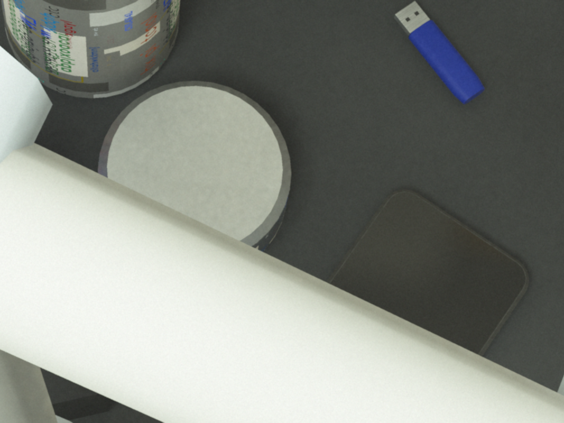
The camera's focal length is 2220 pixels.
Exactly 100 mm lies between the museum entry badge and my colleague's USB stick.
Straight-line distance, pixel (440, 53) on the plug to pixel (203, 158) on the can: 129 mm.
